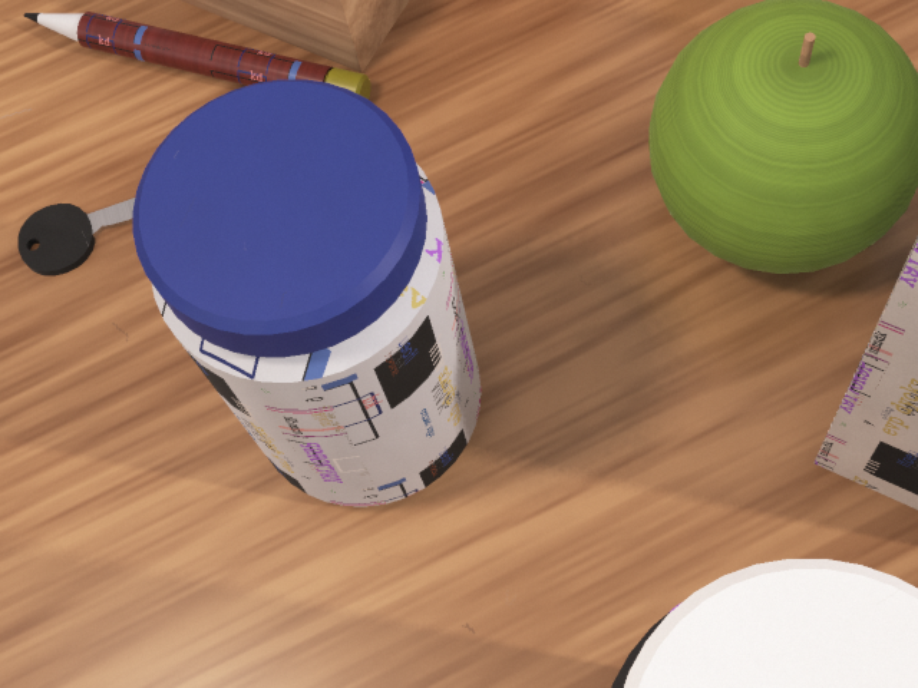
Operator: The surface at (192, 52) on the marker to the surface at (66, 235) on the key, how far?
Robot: 68 millimeters
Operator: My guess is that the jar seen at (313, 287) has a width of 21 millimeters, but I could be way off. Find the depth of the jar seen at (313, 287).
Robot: 241 millimeters
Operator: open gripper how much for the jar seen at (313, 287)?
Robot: 58 millimeters
